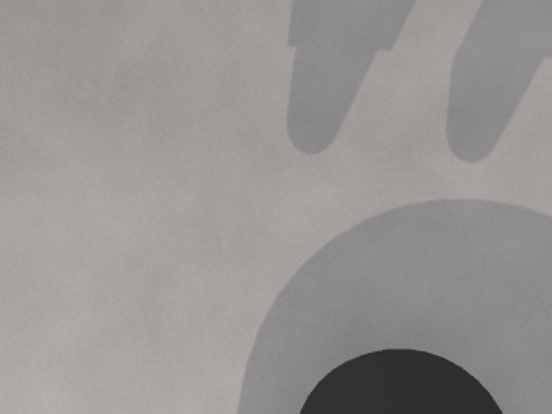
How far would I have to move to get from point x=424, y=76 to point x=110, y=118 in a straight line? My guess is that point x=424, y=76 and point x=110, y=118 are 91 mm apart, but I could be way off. Approx. 83 mm
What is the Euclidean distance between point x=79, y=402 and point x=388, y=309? Approx. 79 mm
